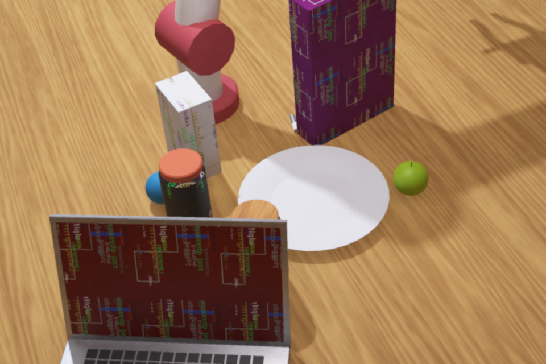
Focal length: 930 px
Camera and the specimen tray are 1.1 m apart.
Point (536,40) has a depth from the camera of 1.9 m.
